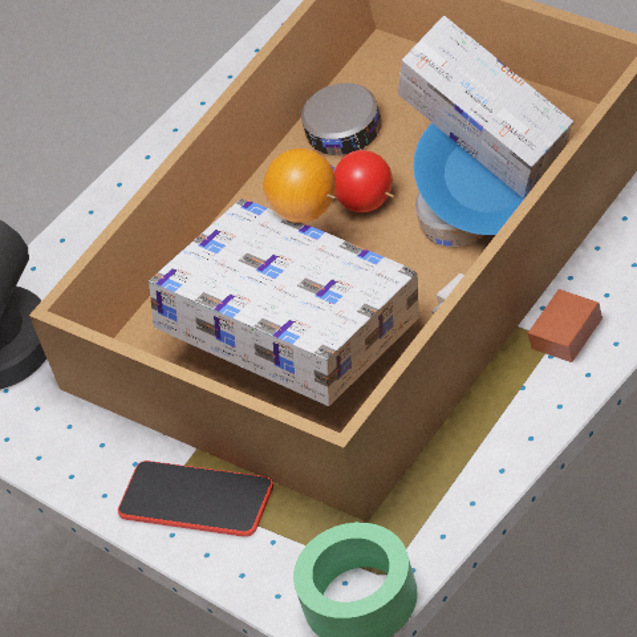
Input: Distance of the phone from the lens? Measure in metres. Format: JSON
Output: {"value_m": 3.24}
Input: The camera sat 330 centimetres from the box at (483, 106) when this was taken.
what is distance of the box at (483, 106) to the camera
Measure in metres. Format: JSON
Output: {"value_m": 3.3}
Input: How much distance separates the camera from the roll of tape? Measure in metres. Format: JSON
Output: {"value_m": 3.14}
